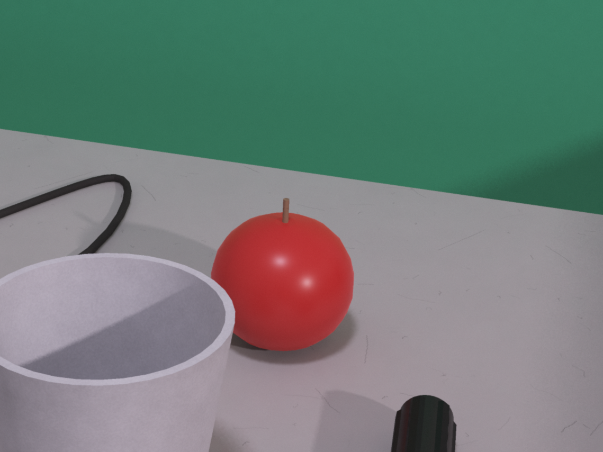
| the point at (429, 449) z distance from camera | 451 mm |
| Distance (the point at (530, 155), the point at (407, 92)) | 84 mm |
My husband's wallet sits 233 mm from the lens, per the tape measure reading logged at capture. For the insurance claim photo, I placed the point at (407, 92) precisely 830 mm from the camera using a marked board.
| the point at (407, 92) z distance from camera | 830 mm |
